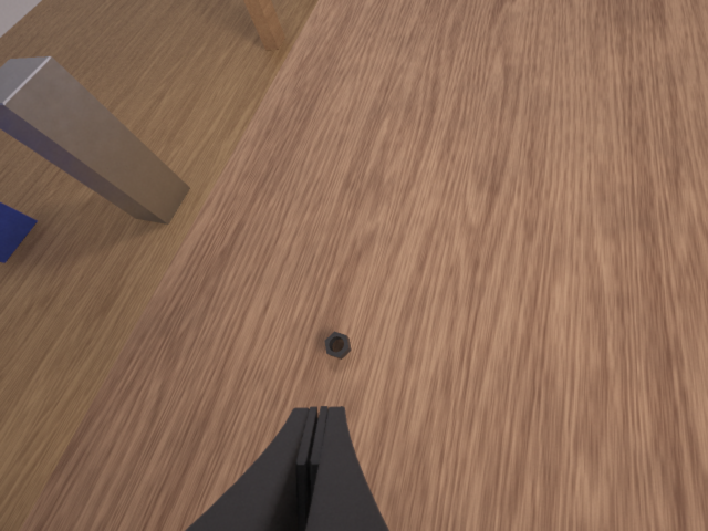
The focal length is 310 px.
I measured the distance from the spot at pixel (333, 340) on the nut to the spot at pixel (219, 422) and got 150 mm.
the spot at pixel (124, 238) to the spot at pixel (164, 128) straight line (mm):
905
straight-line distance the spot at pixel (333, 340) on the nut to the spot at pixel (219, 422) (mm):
150
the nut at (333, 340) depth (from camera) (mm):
336
